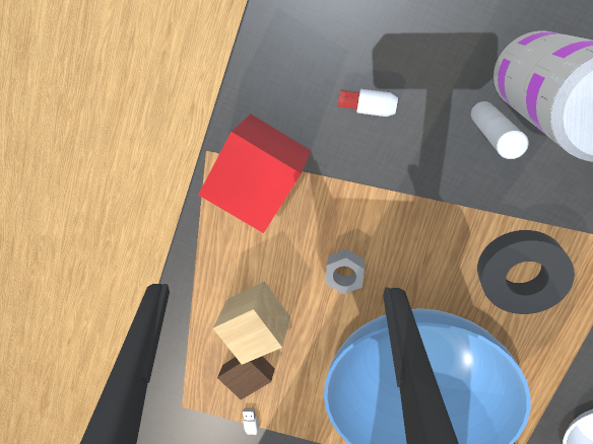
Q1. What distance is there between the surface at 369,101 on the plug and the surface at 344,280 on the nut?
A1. 160 millimeters

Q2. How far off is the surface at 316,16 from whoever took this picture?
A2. 349 millimeters

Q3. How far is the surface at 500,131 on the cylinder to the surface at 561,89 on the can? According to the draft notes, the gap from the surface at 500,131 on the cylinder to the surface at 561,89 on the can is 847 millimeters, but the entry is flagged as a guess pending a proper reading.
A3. 62 millimeters

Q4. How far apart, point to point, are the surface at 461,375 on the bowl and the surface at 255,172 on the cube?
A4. 281 millimeters

